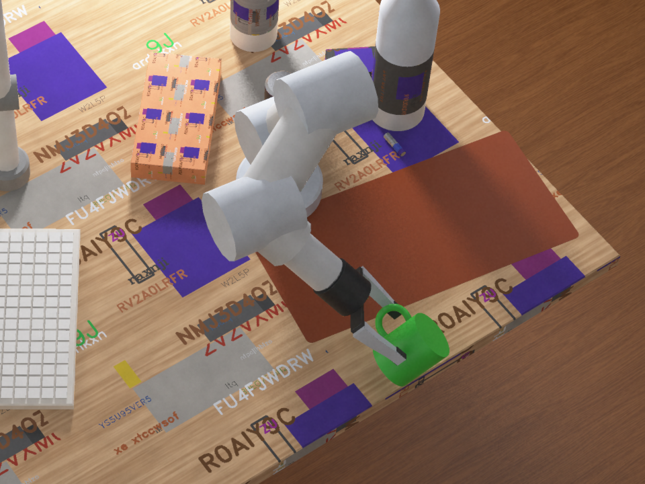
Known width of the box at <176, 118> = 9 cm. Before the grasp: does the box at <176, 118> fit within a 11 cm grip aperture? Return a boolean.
True
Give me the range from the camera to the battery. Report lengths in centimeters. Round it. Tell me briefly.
The depth is 244 cm.
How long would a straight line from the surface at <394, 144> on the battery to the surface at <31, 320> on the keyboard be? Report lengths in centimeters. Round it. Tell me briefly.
It comes to 49 cm.
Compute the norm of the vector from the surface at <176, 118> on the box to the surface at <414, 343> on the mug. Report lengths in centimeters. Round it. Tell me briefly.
It comes to 44 cm.
